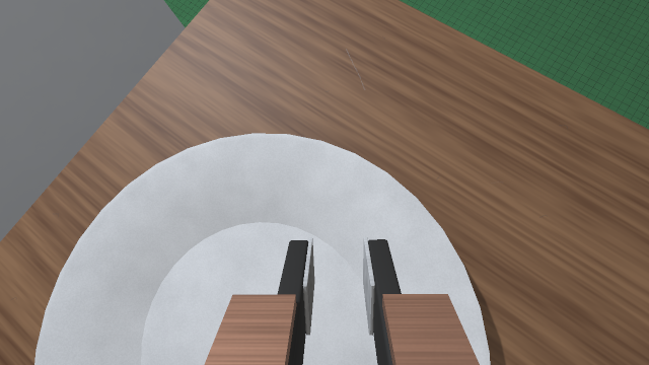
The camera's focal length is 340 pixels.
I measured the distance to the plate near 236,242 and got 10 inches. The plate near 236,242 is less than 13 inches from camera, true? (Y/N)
Y
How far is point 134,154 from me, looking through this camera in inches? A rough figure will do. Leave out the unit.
11
